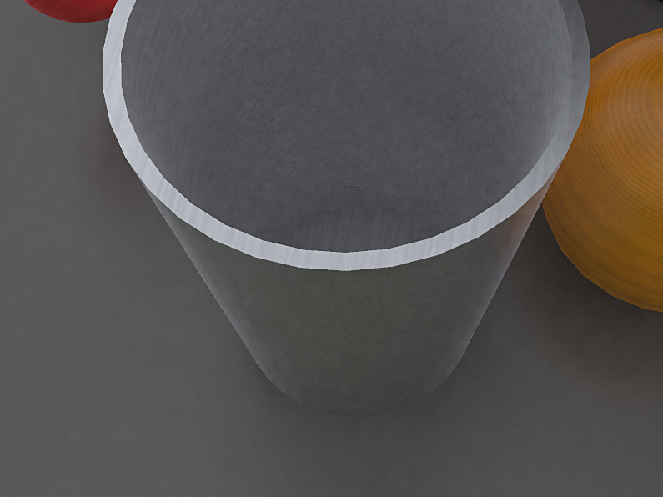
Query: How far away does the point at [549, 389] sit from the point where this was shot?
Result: About 286 mm.
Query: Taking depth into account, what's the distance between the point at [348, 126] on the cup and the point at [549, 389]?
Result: About 77 mm, straight-line.
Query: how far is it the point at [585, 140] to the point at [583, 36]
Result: My estimate is 59 mm.
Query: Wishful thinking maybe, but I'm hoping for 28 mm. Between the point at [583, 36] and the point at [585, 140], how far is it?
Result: Just about 59 mm.
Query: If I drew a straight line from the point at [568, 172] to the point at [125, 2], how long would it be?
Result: Just about 104 mm.
